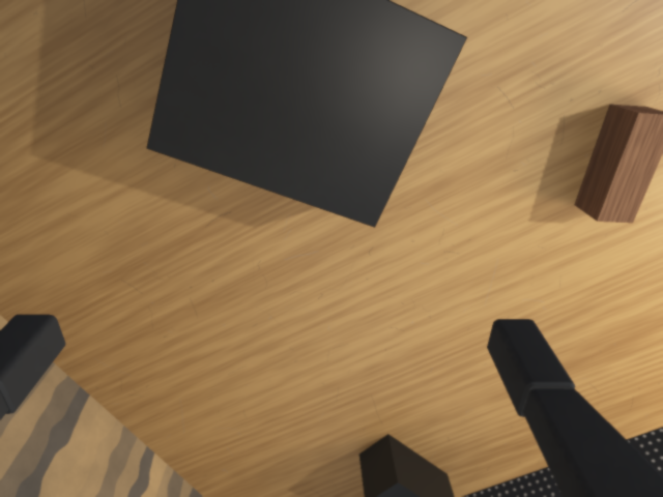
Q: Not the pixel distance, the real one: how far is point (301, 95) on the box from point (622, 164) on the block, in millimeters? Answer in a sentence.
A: From point (301, 95) on the box to point (622, 164) on the block it is 268 mm.
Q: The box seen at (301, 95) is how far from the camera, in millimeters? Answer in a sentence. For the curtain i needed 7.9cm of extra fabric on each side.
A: Relative to the camera, the box seen at (301, 95) sits at a depth of 291 mm.
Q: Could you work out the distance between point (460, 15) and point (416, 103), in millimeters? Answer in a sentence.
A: Going straight from point (460, 15) to point (416, 103) covers 98 mm.
